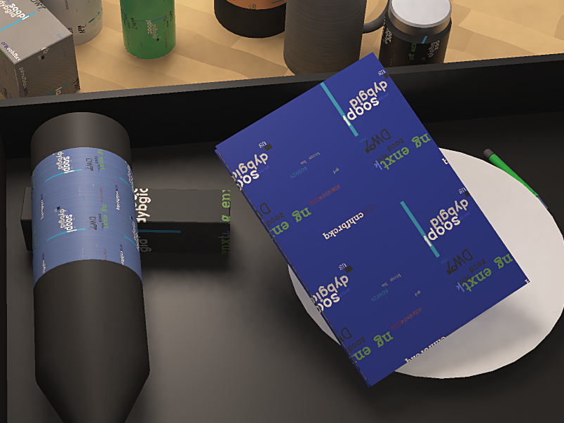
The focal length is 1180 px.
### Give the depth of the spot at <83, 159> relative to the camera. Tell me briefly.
977 mm or so.

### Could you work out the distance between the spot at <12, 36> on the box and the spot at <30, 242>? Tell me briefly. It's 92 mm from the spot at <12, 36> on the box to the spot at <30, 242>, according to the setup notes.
92 mm, as you mentioned.

